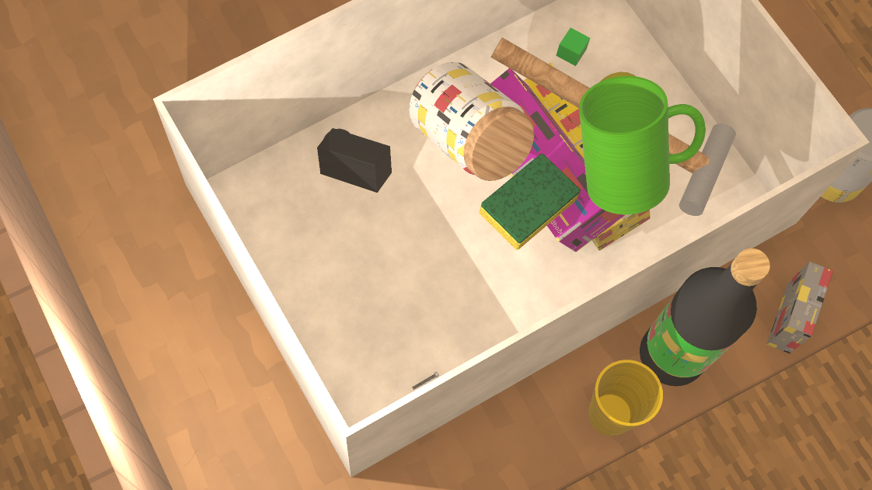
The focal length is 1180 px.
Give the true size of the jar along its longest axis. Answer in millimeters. 138
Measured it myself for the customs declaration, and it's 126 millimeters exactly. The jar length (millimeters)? 126
